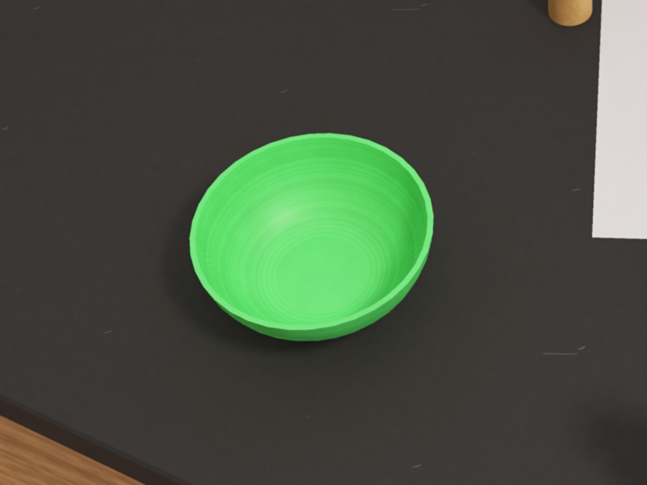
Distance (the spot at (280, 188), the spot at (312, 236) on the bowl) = 3.3 centimeters
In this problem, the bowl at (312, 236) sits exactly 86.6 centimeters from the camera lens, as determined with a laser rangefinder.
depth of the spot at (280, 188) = 86.7 centimeters
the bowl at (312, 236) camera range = 86.6 centimeters
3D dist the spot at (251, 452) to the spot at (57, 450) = 118.1 centimeters
